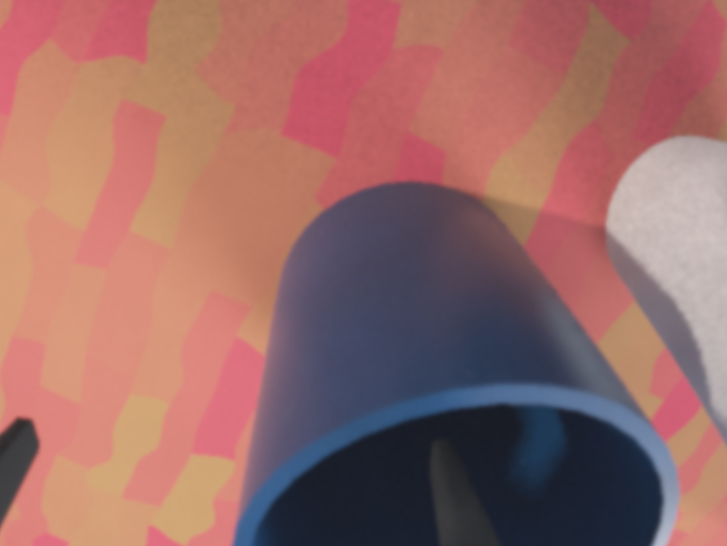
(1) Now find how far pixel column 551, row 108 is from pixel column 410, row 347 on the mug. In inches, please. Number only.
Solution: 4.1
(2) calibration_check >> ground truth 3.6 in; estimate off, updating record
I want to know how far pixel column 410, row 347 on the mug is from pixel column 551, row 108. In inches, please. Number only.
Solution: 3.6
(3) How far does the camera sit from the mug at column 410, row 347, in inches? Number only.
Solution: 3.1
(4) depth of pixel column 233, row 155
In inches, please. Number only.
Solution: 5.7
